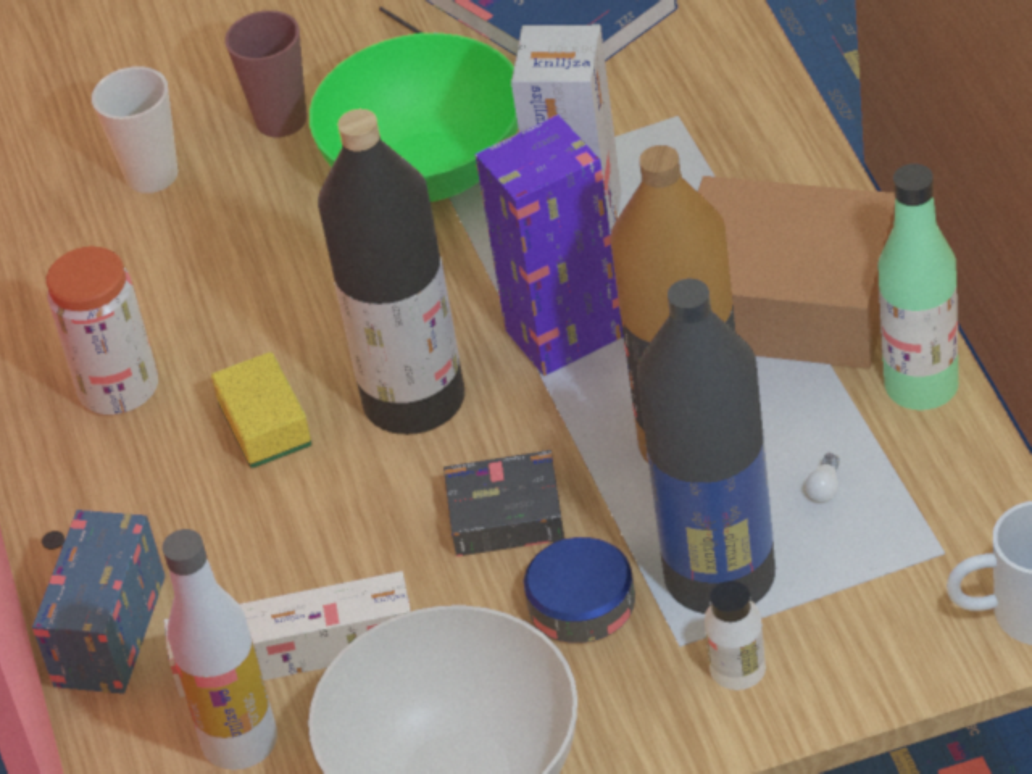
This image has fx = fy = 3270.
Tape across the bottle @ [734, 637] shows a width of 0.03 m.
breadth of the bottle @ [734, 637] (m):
0.03
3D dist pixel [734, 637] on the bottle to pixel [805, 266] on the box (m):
0.27
